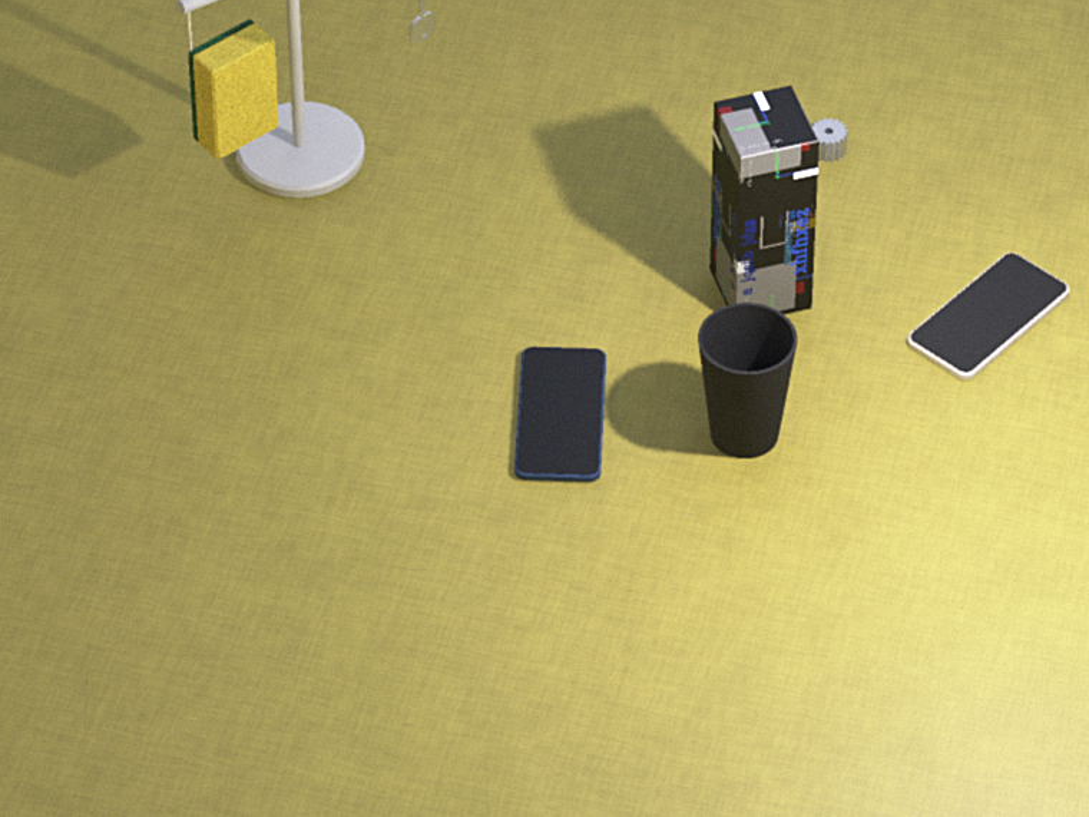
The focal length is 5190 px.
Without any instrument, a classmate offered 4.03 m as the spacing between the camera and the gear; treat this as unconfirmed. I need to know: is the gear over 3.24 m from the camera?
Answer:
Yes.
